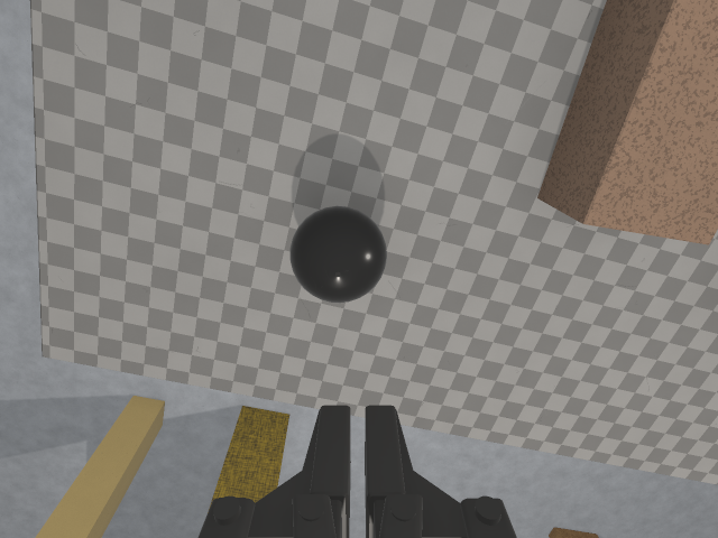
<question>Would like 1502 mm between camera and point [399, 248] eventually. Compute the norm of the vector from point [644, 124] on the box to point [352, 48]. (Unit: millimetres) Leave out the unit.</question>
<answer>150</answer>
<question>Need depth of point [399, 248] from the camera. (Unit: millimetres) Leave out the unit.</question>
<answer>271</answer>
